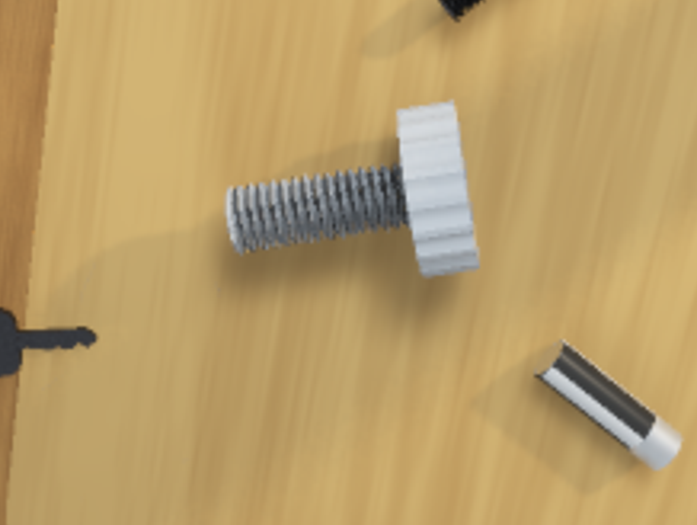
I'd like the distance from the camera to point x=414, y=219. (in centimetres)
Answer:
Approximately 34.5cm.
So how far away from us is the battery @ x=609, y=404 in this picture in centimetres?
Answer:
Approximately 39.5cm.
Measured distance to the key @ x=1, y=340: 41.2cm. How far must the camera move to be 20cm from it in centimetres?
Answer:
21.2cm.
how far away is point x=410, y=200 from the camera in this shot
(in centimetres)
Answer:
Approximately 34.3cm.
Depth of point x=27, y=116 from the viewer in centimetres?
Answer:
Approximately 39.1cm.
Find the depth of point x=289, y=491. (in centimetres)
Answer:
Approximately 42.7cm.
